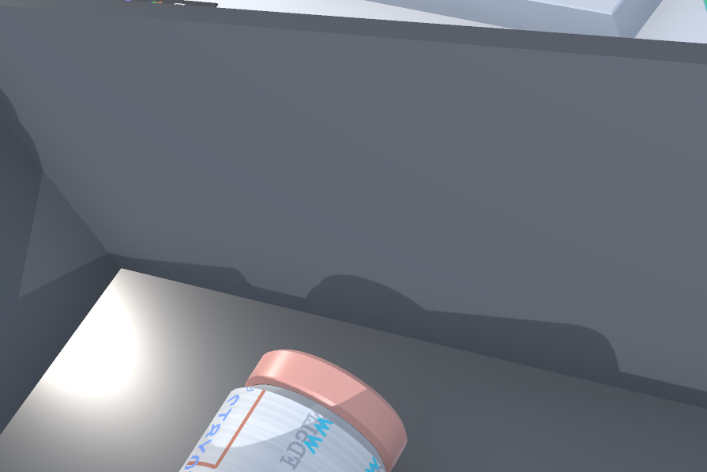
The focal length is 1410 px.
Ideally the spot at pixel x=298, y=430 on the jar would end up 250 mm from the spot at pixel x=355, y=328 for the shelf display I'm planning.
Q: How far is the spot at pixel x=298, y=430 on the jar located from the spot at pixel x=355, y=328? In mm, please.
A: 111 mm.
